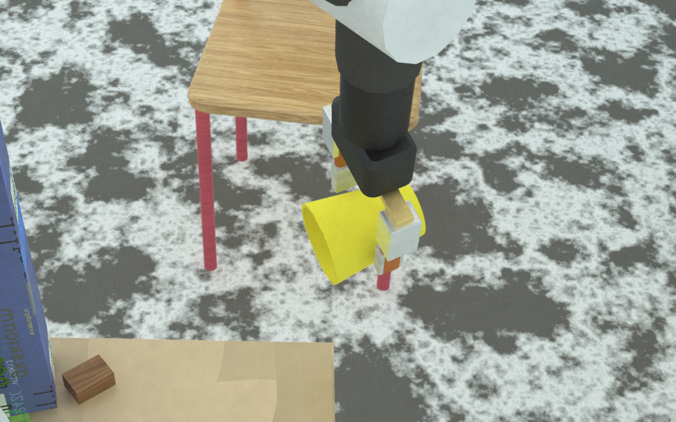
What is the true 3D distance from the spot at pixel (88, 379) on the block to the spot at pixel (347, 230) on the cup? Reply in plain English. The vector from the spot at pixel (88, 379) on the block to the spot at pixel (347, 230) on the cup has a length of 9.1 inches.
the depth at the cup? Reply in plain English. The z-distance from the camera to the cup is 28.4 inches.
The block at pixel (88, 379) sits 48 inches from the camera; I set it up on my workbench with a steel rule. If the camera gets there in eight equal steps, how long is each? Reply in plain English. That comes to 6 inches.
